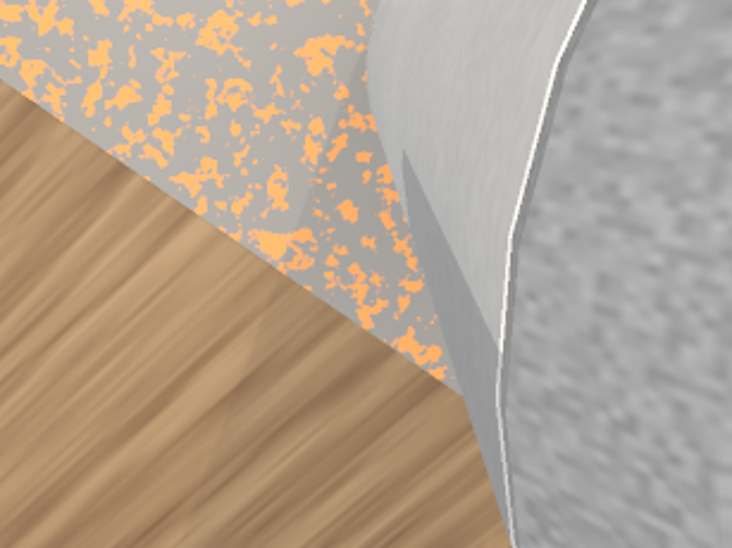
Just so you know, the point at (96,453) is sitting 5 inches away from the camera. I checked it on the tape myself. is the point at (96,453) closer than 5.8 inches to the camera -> Yes.
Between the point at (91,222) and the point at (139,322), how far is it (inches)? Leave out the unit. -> 0.6
